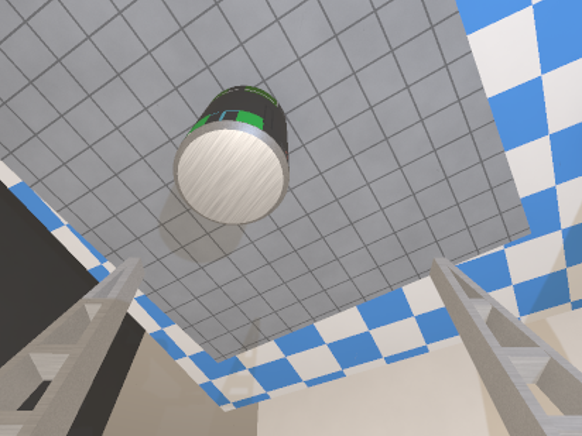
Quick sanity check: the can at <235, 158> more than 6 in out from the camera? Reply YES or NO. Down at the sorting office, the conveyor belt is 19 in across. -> YES
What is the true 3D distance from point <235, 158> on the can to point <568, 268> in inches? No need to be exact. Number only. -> 16
